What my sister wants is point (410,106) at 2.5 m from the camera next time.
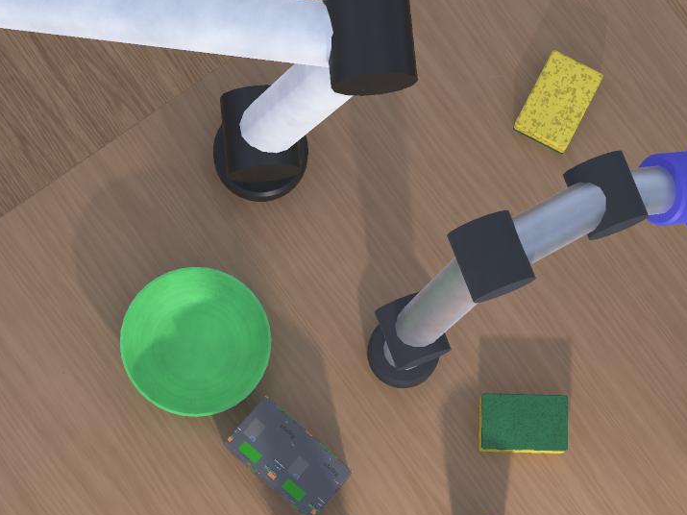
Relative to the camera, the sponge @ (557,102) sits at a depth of 2.5 m.
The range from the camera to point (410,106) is 2.6 m.
